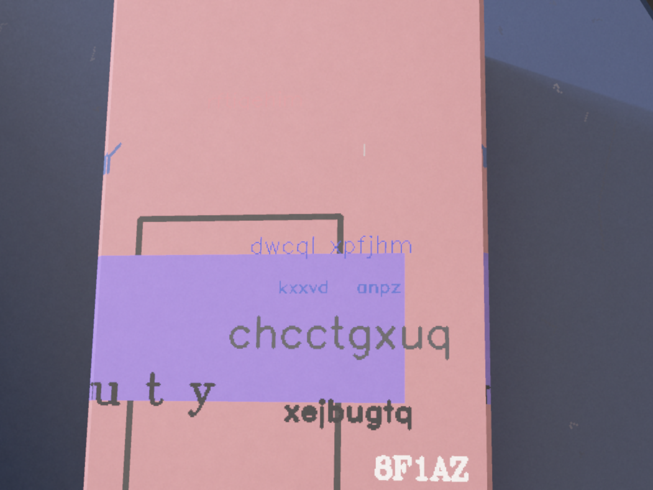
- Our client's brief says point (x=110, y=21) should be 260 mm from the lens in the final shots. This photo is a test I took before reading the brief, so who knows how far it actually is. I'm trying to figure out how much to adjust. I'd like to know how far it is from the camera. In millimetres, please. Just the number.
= 283
